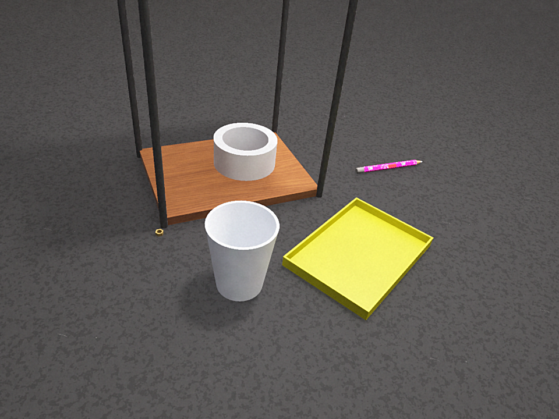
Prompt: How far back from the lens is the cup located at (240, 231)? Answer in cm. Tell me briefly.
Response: Approximately 57 centimetres.

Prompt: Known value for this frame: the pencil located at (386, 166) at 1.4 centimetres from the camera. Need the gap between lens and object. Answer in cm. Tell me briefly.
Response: I think there's been a mix-up: it looks like 81 centimetres, not 1.4 centimetres.

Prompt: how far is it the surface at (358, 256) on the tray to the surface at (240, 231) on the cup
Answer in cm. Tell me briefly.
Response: I'd say 18 centimetres.

